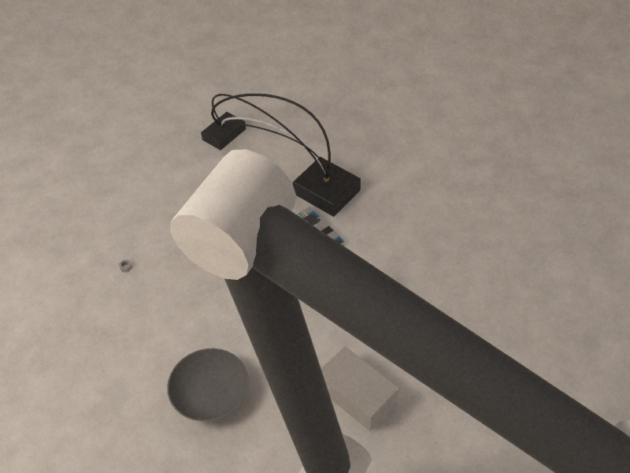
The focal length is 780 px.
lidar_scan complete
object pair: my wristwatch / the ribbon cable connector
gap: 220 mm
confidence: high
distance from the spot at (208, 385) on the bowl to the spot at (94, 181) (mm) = 662
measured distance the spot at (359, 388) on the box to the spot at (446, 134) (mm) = 804
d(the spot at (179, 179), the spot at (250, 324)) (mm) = 1080
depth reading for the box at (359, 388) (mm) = 1498
